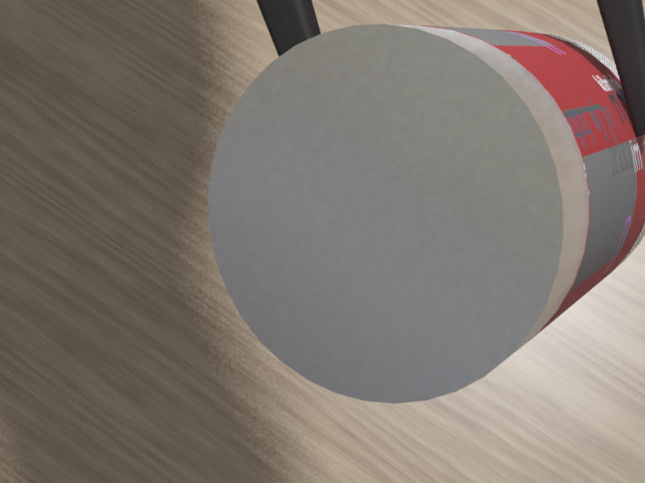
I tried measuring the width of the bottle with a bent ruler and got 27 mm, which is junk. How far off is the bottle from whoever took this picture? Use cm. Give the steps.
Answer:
Actual size ≈ 4.9 cm
Edges: (307, 40), (540, 331)
Size in pixels = √((540 - 307)² + (331 - 40)²) = 373 px
Focal length ≈ 1240 px
Distance = focal length × actual size / size in pixels = 1240 × 4.9 / 373 = 16.3 cm
